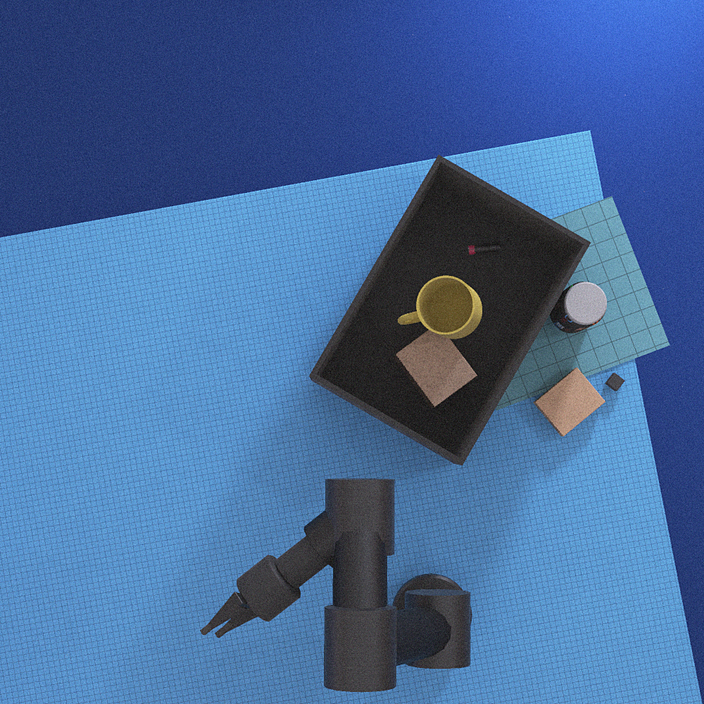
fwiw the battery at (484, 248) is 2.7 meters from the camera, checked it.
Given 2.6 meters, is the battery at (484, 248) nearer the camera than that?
no
